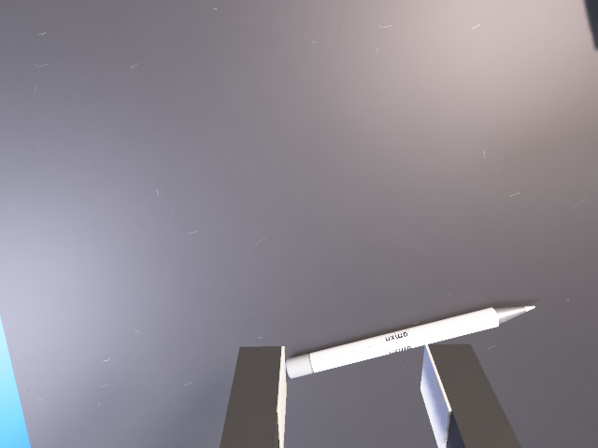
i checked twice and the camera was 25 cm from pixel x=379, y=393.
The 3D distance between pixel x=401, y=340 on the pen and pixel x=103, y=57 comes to 19.7 cm.
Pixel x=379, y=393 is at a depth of 25 cm.
